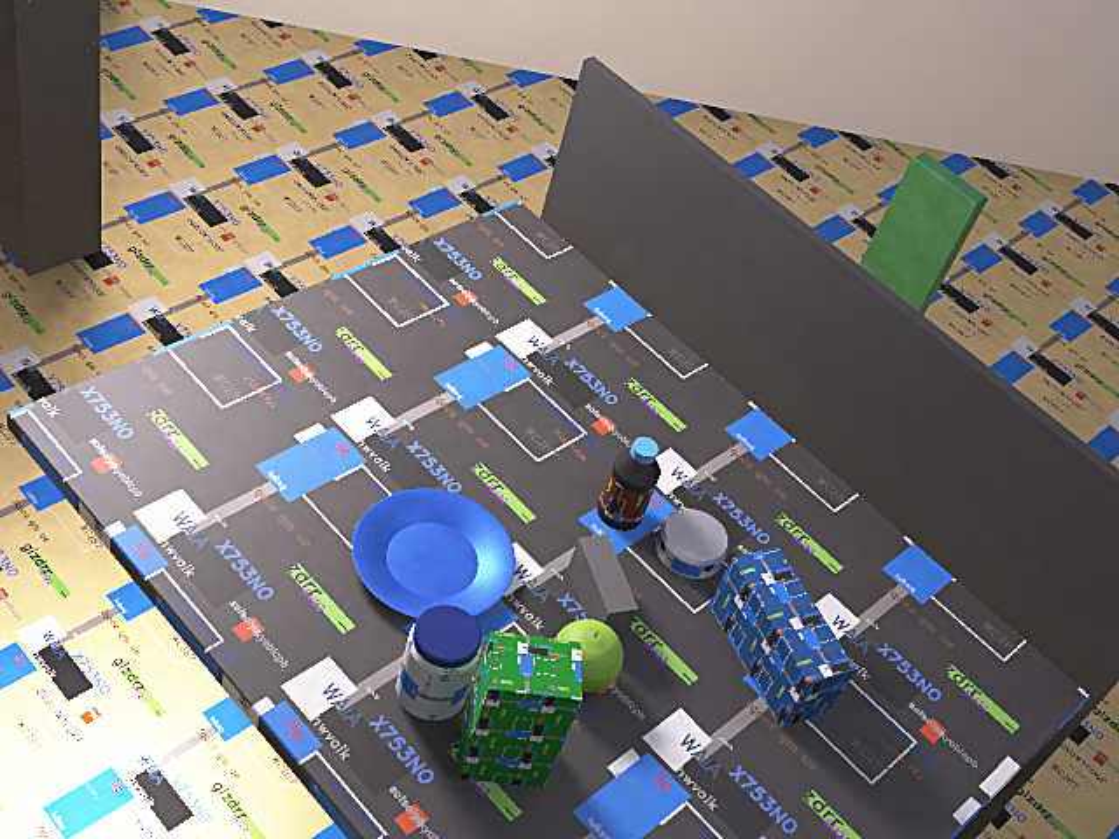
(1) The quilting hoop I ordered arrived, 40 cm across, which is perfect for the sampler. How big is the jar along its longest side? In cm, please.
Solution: about 12 cm
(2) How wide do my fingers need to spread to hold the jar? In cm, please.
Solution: about 7 cm
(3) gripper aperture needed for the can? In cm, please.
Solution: about 8 cm
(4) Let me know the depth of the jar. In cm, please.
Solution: about 144 cm
